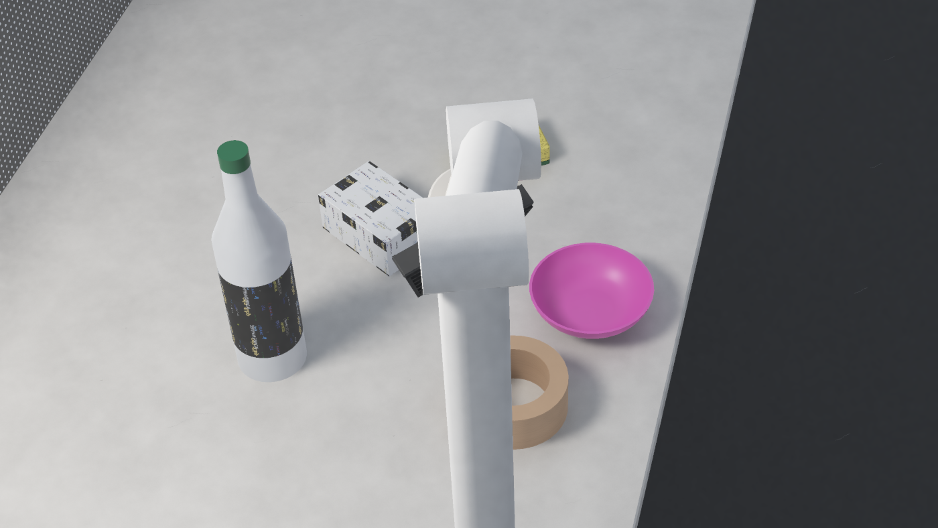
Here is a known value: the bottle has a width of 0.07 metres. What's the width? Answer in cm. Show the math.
Physical size ≈ 7.0 cm (given)
There's nothing to calculate: the width is 7.0 cm.
